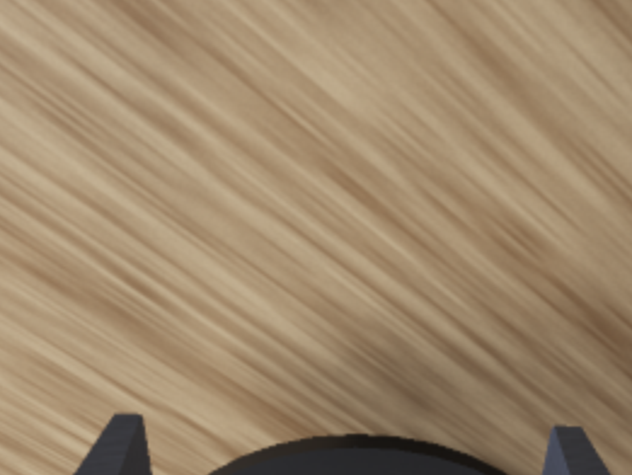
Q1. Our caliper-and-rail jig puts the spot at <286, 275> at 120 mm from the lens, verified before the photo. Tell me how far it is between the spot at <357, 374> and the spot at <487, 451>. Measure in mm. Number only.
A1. 27

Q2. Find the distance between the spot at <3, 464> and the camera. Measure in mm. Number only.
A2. 144

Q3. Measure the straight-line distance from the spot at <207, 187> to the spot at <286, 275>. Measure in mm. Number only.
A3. 17

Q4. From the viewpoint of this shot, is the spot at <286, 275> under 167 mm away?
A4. yes

